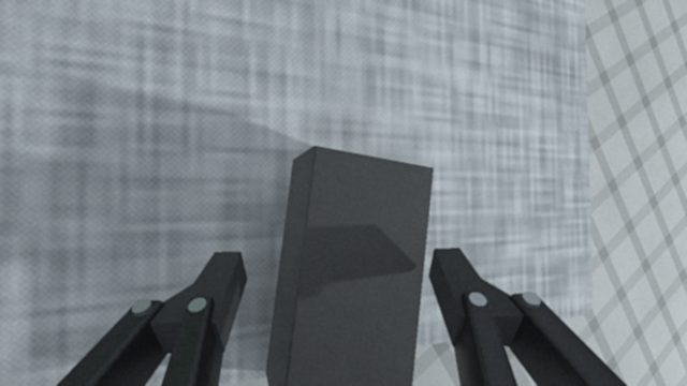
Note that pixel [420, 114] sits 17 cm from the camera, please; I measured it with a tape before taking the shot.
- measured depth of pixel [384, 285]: 11.5 cm
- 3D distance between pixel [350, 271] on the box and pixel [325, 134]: 7 cm
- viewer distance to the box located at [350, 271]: 11 cm
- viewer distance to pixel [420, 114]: 17 cm
